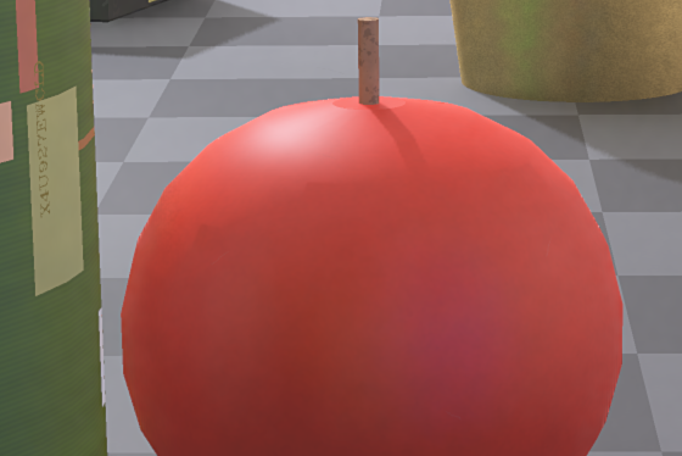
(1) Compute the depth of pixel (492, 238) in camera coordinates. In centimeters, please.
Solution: It's about 30.2 centimeters away.
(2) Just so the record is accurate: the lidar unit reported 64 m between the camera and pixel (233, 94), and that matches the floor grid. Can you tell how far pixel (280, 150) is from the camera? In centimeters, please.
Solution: I'd say 31 centimeters.
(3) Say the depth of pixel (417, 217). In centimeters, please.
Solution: That's 30.1 centimeters.
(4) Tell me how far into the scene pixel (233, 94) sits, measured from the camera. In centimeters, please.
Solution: About 63.9 centimeters, going by the photo. Is 64 m a typo?
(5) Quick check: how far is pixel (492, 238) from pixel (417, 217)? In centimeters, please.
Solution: The distance is about 0.9 centimeters.
